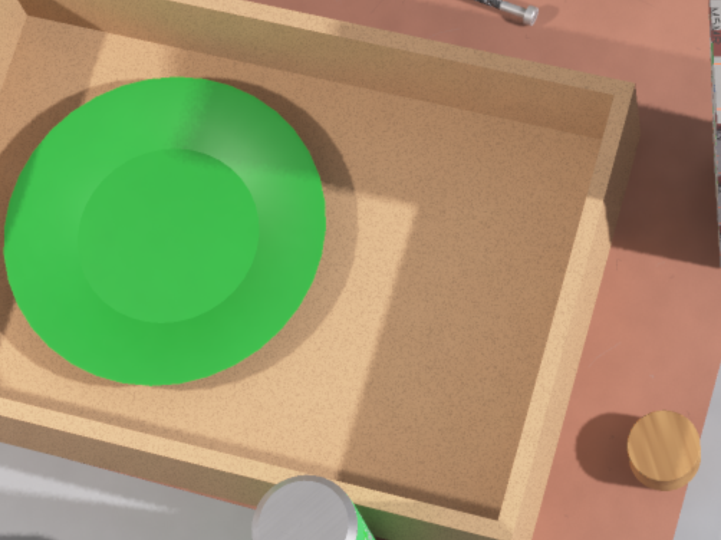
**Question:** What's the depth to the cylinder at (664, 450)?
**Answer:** About 4.6 ft.

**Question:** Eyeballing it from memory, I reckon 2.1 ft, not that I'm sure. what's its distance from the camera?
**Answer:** About 4.6 ft.

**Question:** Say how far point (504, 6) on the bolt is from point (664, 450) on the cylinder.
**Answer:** About 0.9 ft.

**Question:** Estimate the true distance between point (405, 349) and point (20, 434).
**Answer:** About 0.7 ft.

